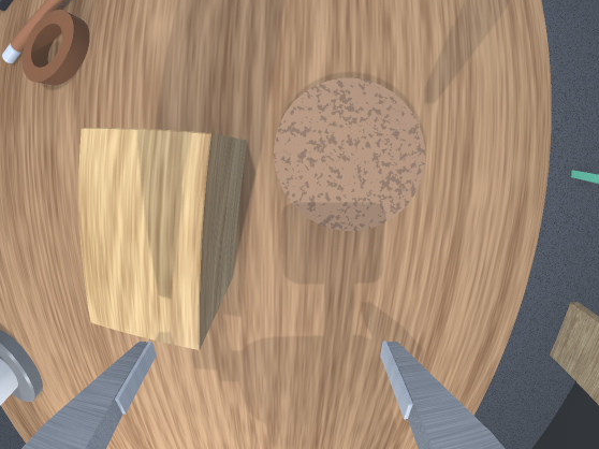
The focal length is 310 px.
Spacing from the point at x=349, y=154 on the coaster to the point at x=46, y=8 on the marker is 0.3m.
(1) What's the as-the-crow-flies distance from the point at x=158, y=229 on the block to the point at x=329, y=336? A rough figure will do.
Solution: 0.18m
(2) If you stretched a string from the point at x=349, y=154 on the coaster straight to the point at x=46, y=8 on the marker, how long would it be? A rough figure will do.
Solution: 0.3m
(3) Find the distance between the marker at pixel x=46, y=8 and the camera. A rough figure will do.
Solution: 0.16m
